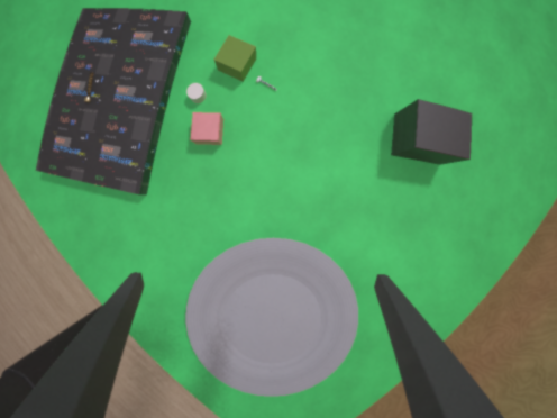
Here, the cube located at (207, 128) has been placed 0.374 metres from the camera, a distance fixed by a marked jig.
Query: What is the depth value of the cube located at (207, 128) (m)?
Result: 0.374 metres.
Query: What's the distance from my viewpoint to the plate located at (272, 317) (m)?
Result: 0.415 metres.
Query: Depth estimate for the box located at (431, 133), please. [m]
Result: 0.34 metres.
